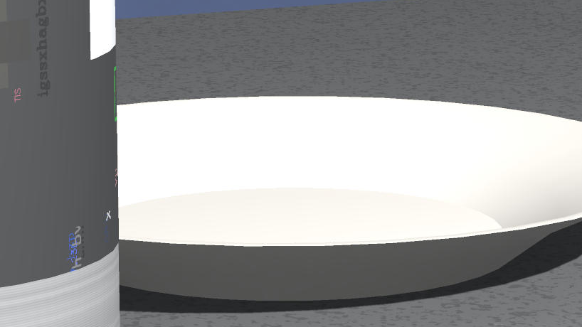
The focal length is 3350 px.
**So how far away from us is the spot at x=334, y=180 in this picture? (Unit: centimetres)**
84.3 cm

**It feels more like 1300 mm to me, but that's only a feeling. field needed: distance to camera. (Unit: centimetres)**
84.3 cm

